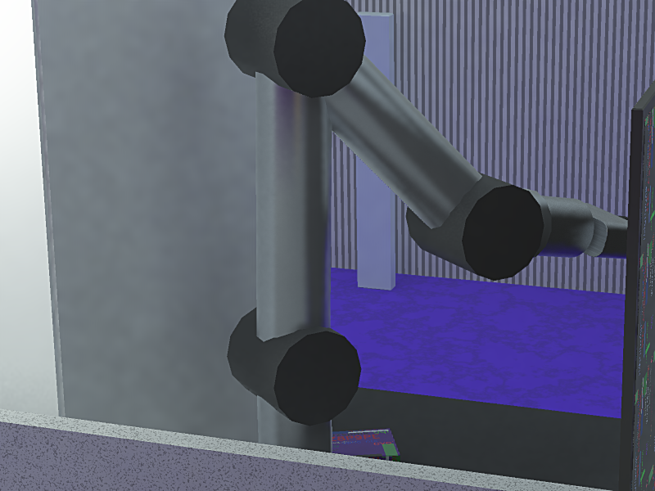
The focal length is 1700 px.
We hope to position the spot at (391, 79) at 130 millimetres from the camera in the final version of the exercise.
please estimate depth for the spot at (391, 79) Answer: 4940 millimetres
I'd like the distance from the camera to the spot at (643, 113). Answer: 1161 millimetres
